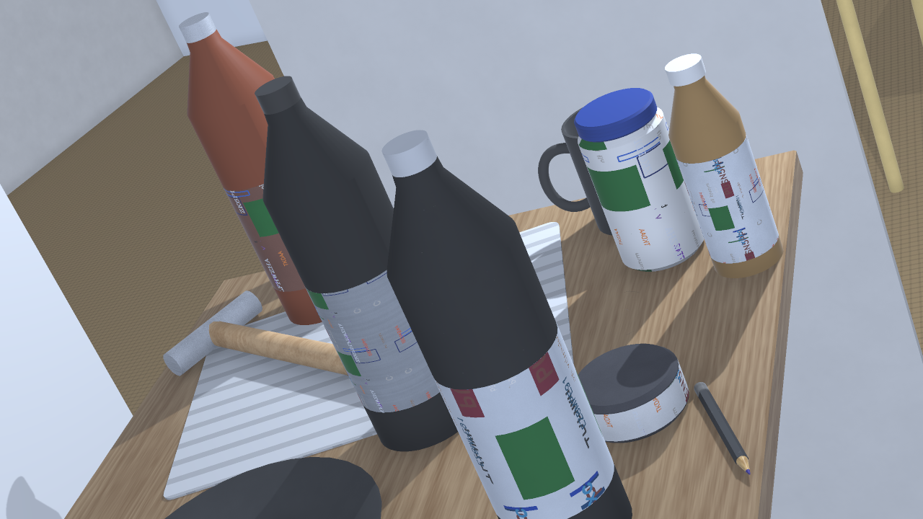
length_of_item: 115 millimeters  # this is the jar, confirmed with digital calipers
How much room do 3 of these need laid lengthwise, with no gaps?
It works out to 345 millimeters.
